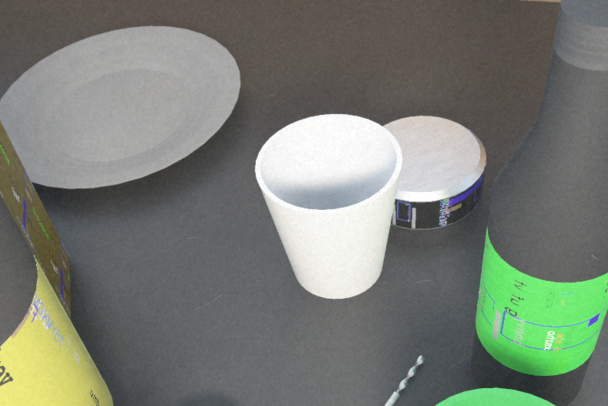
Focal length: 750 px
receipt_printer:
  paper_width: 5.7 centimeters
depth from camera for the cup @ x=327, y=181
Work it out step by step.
Physical size ≈ 7.7 cm
Endpoints: (262, 192), (391, 216)
Apparent size = √((391 − 262)² + (216 − 192)²) = 131 px
Depth = focal length × physical size / apparent size = 750 × 7.7 / 131 = 44.1 cm
